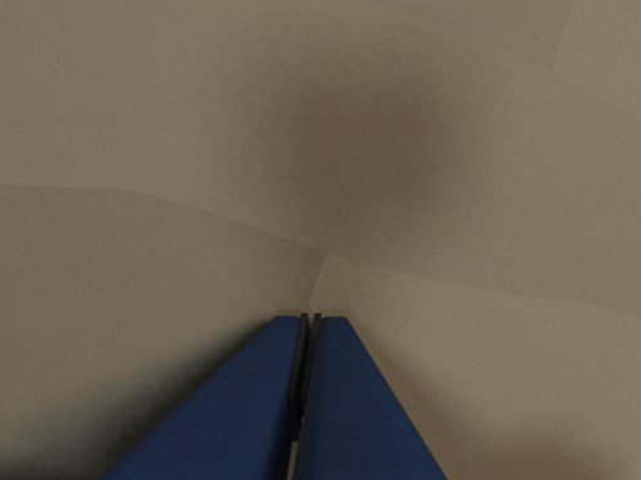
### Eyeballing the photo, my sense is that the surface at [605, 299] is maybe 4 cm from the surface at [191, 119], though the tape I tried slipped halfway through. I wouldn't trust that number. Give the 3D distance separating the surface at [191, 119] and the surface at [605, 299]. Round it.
8 cm

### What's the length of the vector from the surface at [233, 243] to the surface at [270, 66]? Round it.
3 cm

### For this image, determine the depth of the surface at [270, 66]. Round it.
13 cm

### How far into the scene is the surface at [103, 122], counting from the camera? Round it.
13 cm

